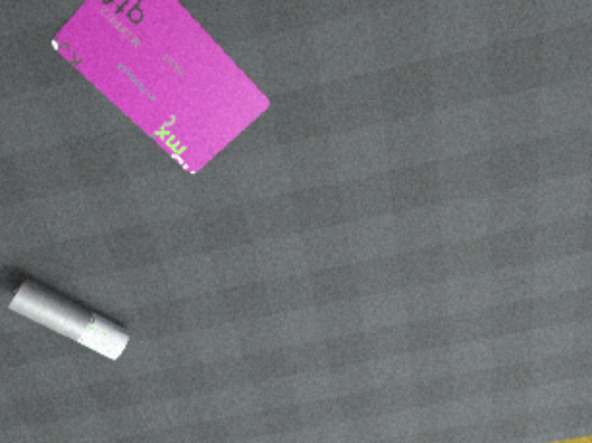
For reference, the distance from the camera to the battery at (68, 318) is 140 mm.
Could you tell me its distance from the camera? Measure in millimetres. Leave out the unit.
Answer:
140
